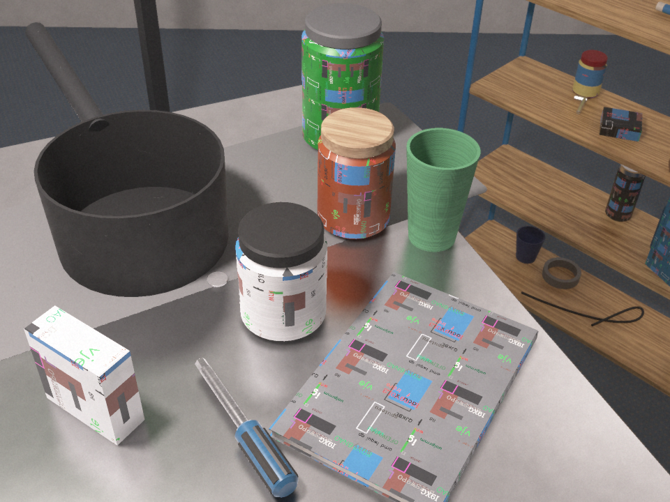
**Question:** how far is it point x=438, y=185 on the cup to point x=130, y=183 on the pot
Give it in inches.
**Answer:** 13

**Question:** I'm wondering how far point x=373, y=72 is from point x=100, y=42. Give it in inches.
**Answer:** 97.2

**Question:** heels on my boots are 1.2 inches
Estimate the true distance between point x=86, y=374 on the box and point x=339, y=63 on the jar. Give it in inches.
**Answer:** 16.6

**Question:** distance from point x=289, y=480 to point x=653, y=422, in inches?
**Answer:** 57

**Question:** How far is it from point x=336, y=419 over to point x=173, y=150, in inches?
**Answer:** 13.6

